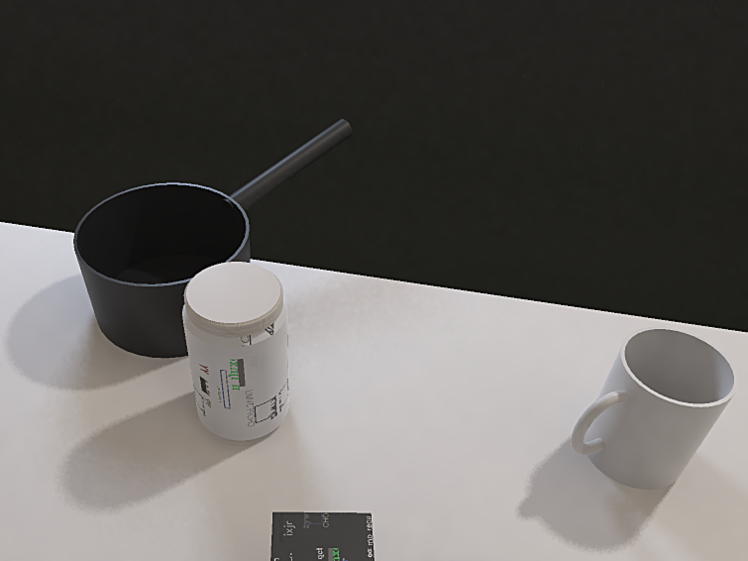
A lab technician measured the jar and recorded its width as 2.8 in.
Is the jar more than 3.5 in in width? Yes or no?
no
